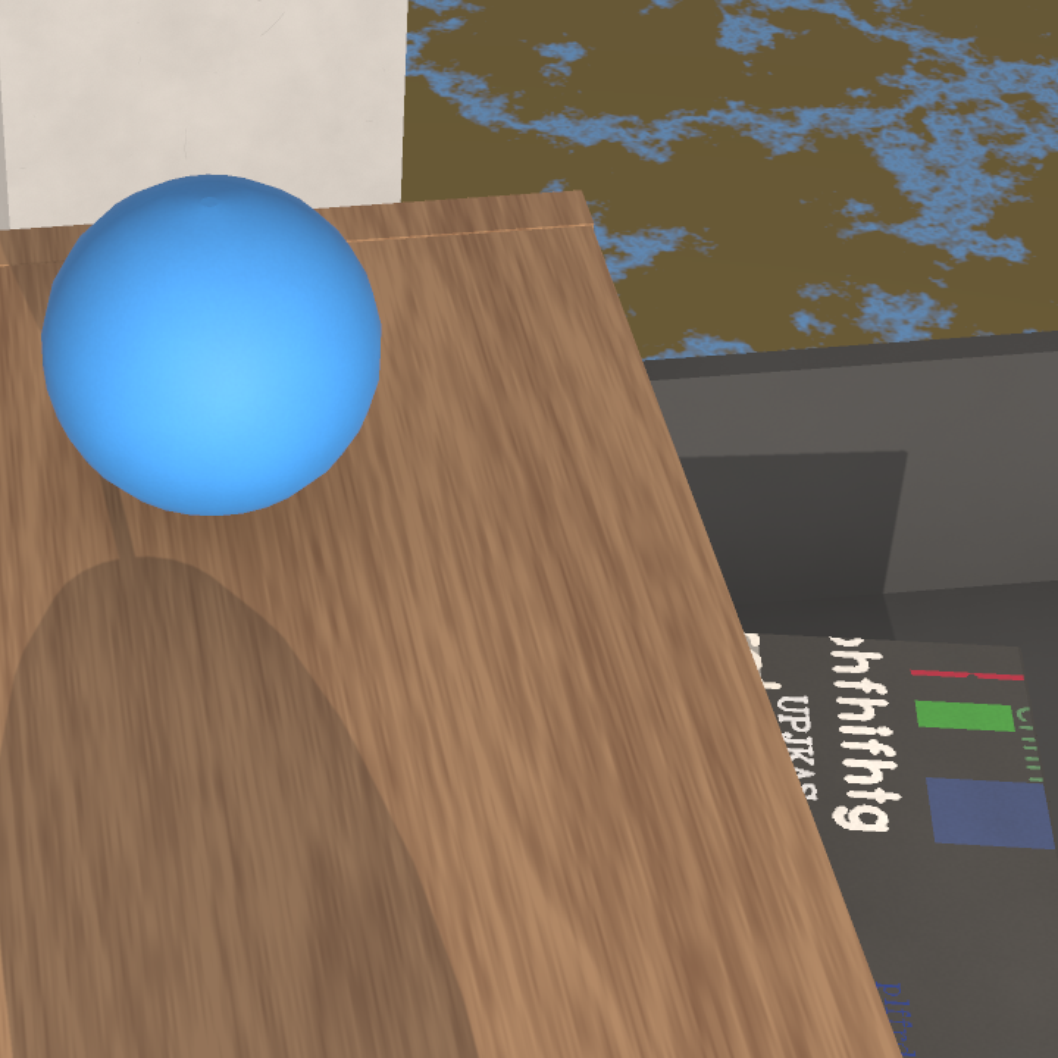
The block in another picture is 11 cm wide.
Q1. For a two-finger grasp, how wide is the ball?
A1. about 6.5 cm

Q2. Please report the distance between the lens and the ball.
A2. about 54 cm

